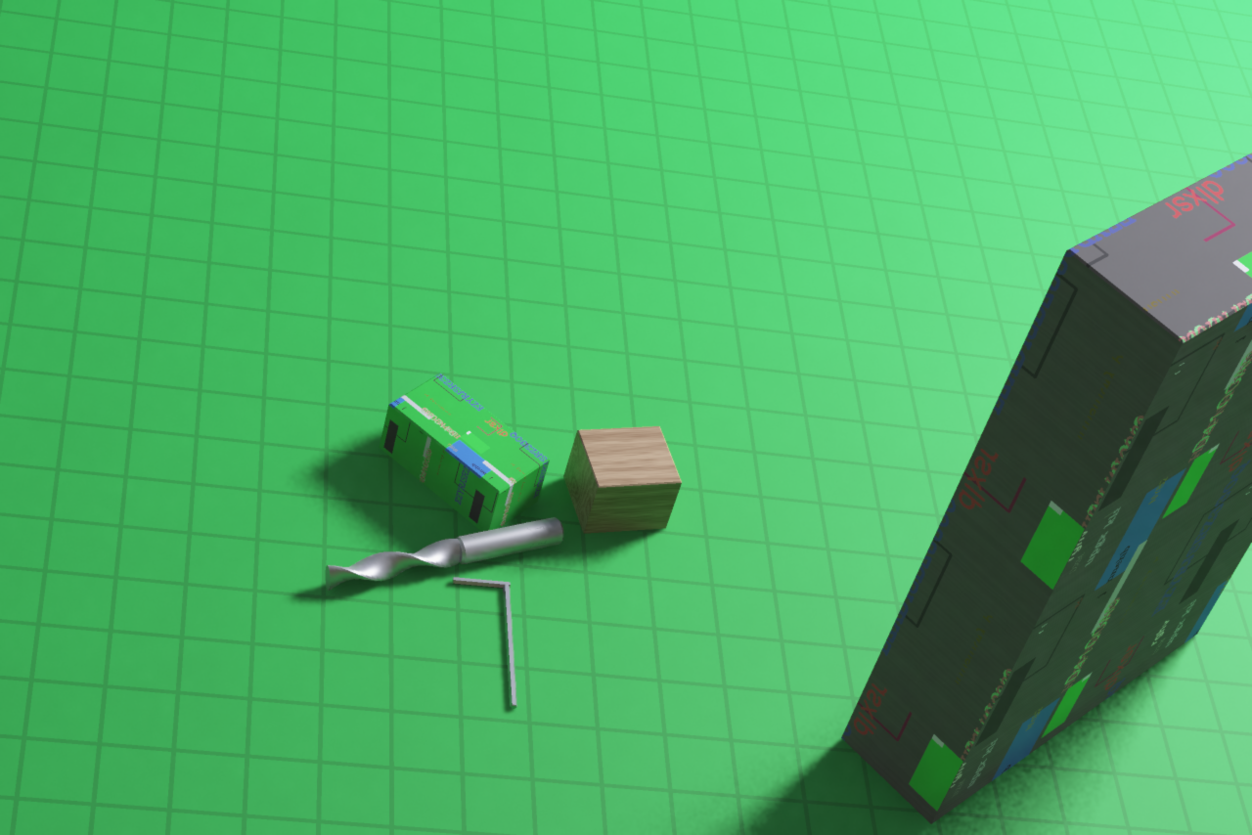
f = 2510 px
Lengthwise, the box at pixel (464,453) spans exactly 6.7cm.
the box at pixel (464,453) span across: 3.8cm
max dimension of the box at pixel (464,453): 6.7cm
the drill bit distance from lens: 96.3cm
